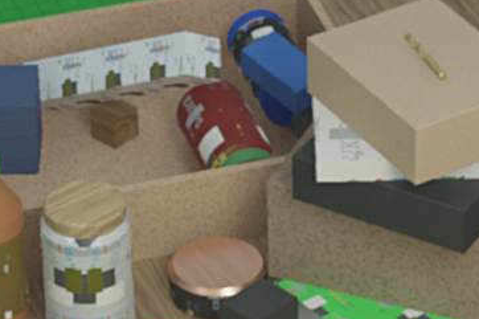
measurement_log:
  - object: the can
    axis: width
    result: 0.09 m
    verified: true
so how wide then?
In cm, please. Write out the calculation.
Physical size: about 9.0 cm (your figure)
Answer: 9.0 cm
